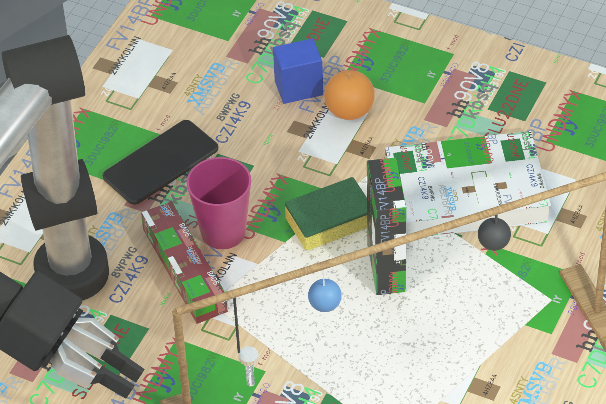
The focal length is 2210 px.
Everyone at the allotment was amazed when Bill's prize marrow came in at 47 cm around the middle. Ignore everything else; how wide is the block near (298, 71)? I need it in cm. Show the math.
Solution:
Depth ≈ 308.6 cm
Opposite edges: (274, 76), (322, 65)
Size in the image = √((322 − 274)² + (76 − 65)²) = 49 px
True size = depth × size in the image ÷ focal length = 308.6 × 49 ÷ 2210 = 6.8 cm
